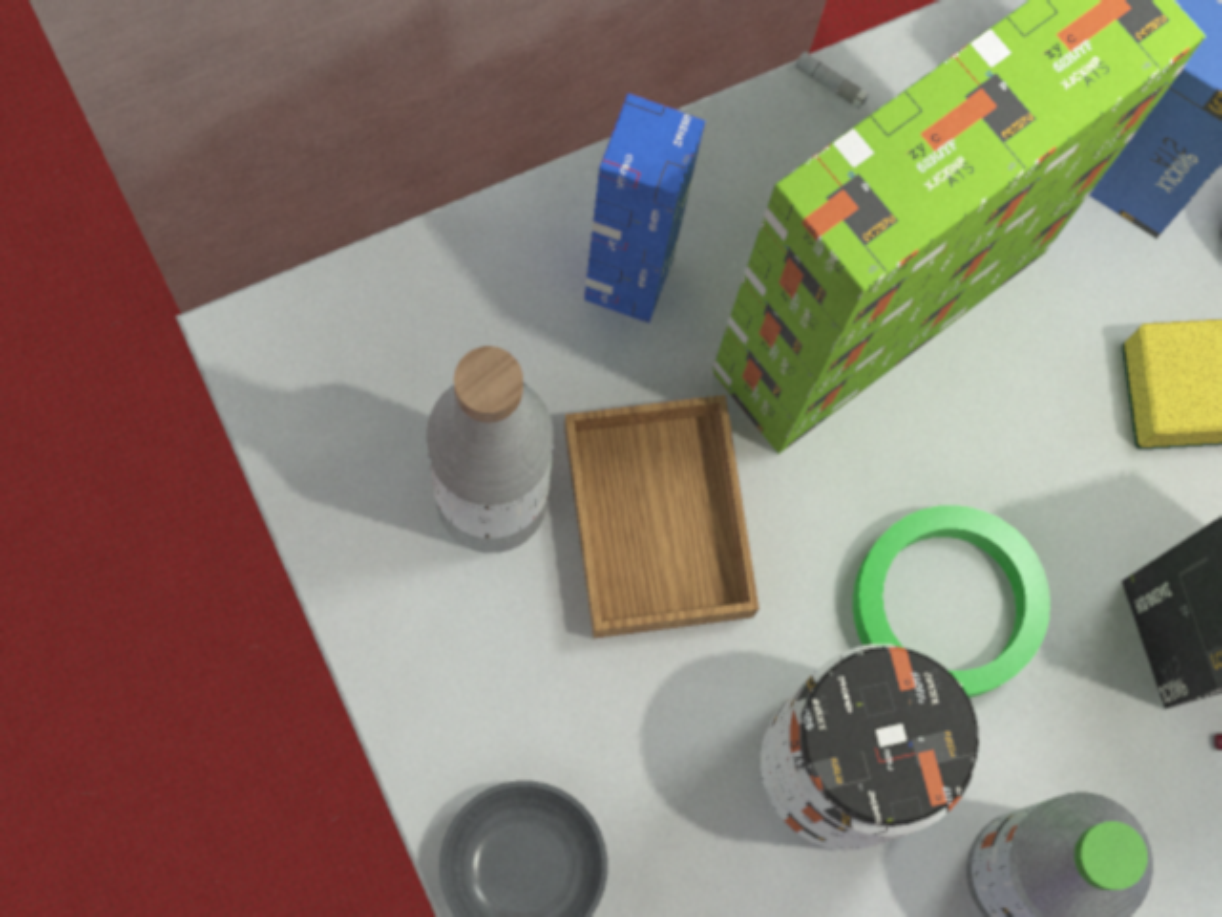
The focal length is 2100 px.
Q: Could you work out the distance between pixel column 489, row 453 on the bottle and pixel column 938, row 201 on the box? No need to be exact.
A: Approximately 9 in.
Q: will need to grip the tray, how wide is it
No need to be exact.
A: Approximately 3 in.
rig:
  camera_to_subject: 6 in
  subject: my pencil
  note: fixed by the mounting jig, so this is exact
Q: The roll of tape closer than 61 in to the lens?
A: yes
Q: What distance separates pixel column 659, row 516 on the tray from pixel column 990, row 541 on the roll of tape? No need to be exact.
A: The distance is about 7 in.
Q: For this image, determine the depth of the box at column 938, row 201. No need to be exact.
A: The depth is 35 in.
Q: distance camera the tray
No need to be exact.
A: Estimated at 44 in.
